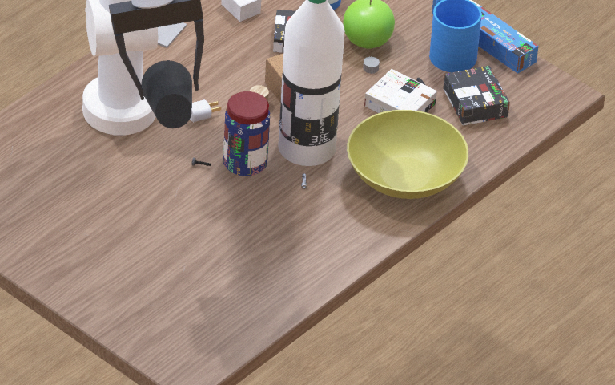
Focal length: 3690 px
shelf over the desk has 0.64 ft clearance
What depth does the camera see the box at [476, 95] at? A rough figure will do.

19 ft.

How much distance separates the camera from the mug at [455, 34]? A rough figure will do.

19 ft.

